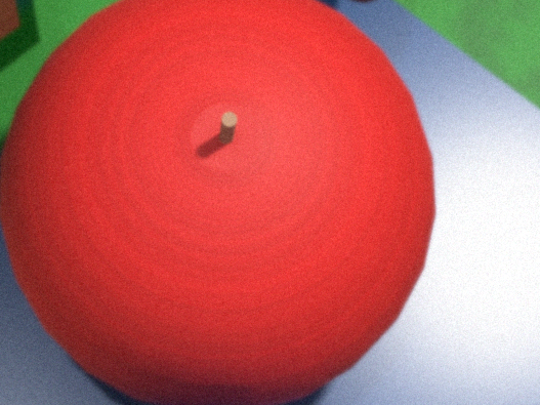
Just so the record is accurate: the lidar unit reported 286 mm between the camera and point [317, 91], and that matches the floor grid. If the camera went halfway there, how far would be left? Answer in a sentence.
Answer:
It works out to 143 mm.
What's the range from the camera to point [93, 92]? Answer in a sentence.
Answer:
The depth is 286 mm.
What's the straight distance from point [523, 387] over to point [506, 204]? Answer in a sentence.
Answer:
I get 39 mm.
